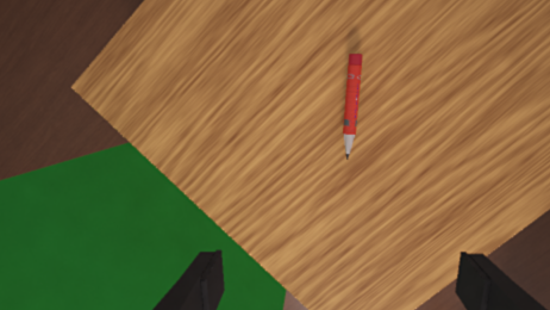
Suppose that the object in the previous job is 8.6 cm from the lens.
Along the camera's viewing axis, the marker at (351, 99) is 37.2 cm out.
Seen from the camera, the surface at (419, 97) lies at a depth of 37.4 cm.
